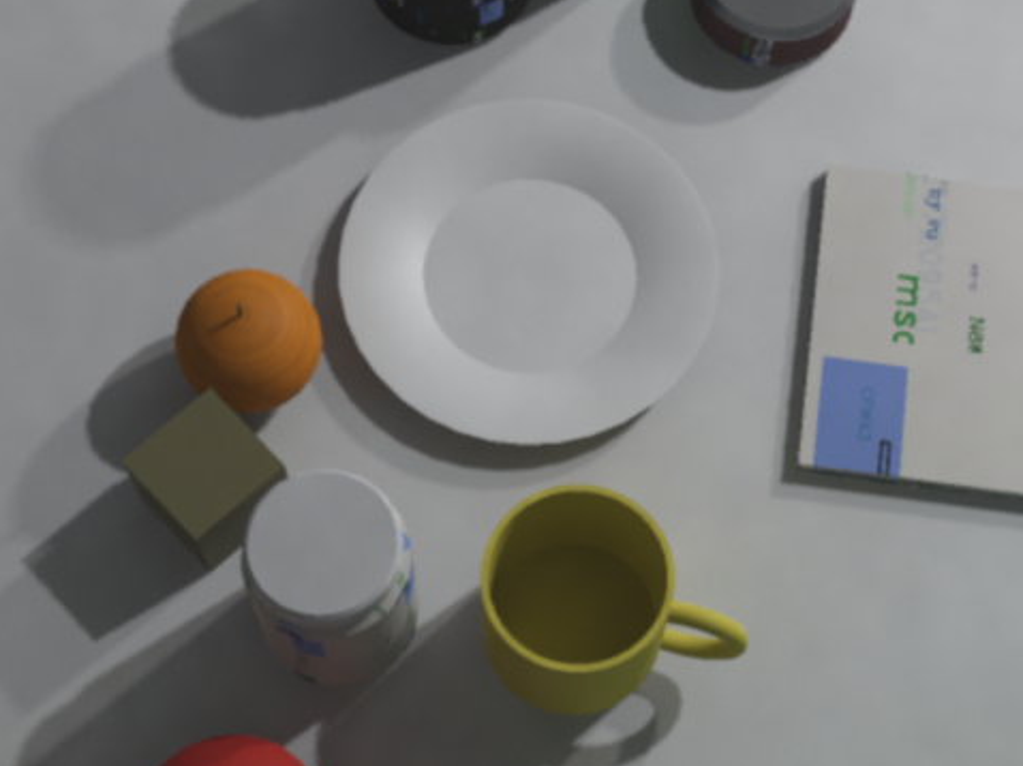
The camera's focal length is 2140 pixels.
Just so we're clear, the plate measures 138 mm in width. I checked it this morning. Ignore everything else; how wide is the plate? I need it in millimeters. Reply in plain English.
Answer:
138 mm wide.
